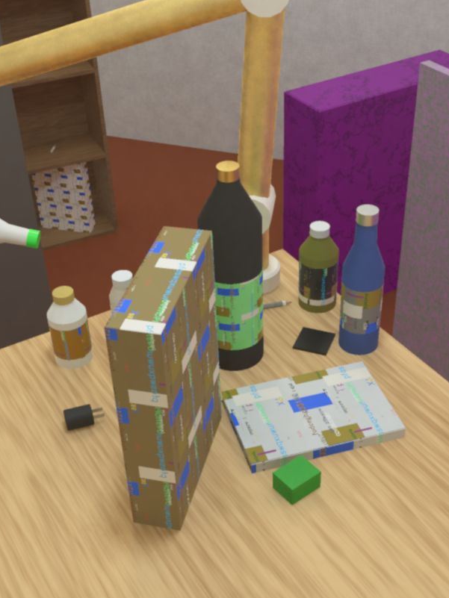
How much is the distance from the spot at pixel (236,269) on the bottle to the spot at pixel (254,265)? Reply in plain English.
Straight-line distance, the spot at pixel (236,269) on the bottle to the spot at pixel (254,265): 28 millimetres.
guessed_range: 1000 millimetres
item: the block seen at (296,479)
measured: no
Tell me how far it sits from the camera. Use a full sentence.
Along the camera's viewing axis, the block seen at (296,479) is 1061 millimetres out.
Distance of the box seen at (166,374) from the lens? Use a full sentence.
Measured from the camera, the box seen at (166,374) is 903 millimetres away.
